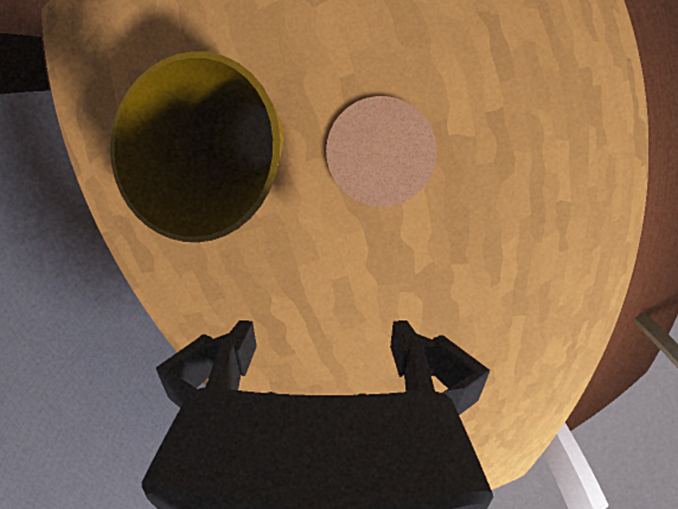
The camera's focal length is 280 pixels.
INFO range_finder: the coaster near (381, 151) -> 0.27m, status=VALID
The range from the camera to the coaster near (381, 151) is 0.27m.
